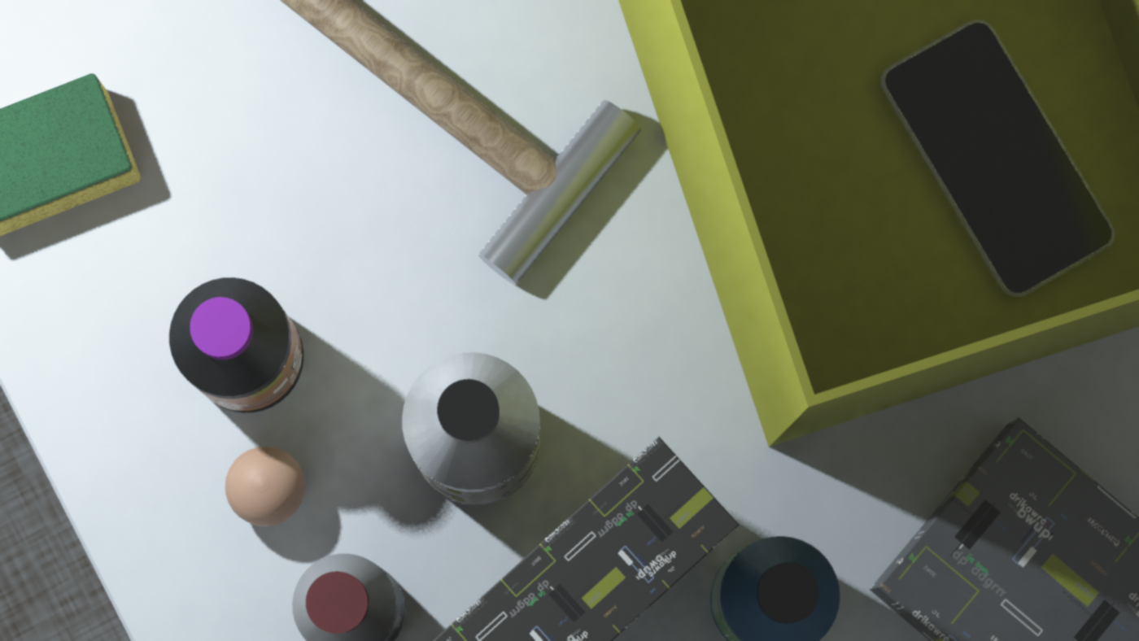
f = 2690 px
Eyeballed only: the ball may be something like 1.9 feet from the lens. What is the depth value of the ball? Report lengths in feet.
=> 4.7
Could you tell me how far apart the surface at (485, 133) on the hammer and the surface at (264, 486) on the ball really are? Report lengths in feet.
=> 0.7
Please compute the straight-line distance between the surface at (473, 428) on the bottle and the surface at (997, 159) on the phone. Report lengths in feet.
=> 1.2
